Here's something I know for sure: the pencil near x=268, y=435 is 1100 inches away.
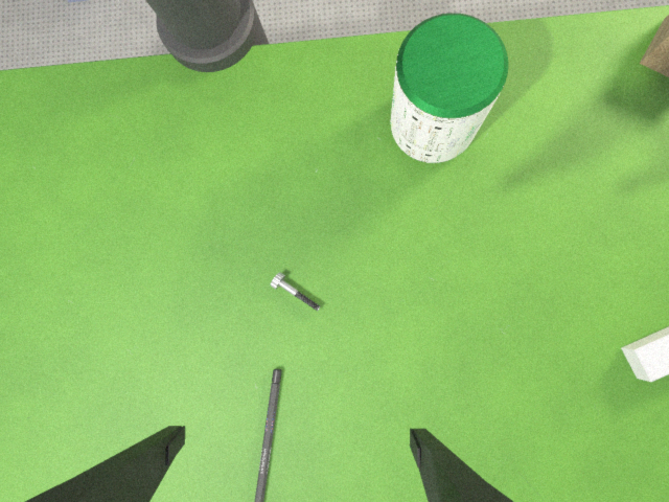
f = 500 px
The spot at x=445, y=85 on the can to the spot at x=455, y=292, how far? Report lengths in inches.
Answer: ~6.8 inches.
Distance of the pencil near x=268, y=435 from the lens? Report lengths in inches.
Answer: I think there's been a mix-up: it looks like 16.2 inches, not 1100 inches.
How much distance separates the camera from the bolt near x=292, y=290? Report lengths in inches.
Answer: ~16.6 inches.
